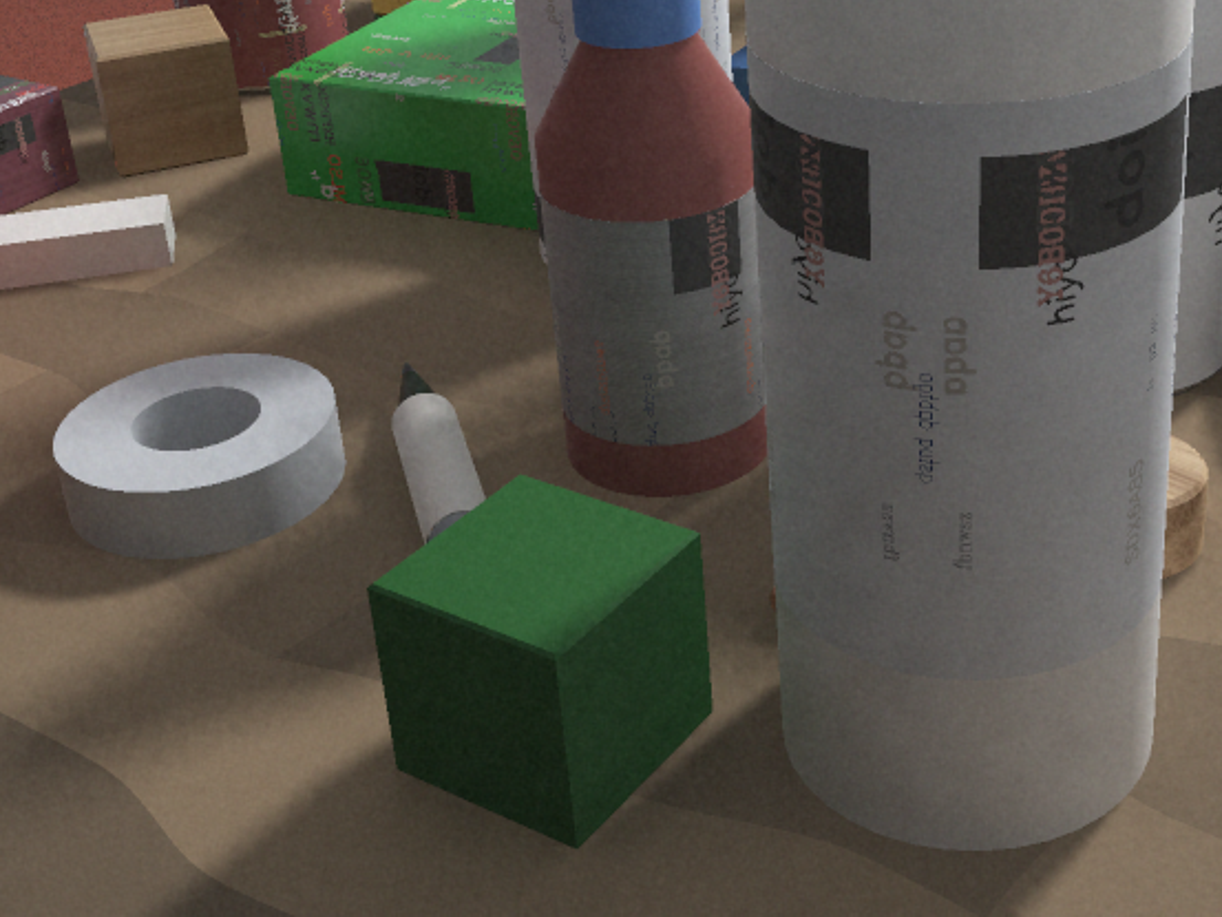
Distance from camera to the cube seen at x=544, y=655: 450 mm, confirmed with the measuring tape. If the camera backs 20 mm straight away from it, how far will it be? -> 470 mm.
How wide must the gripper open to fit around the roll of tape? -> 89 mm.
